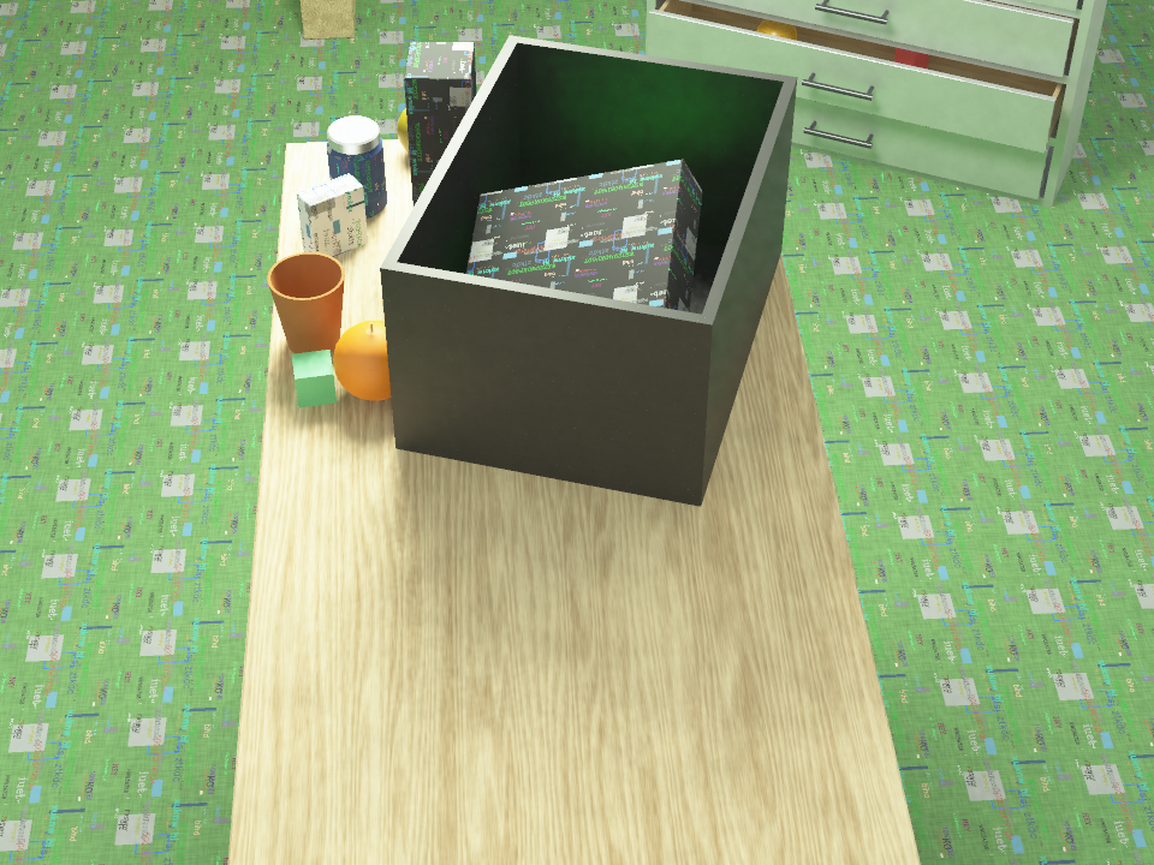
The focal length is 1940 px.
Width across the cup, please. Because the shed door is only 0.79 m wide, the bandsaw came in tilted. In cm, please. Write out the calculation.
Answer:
Distance ≈ 191.7 cm
Edges: (274, 302), (341, 302)
Size in pixels = 341 - 274 = 67 px
True size = distance · size in pixels / focal length = 191.7 · 67 / 1940 = 6.6 cm
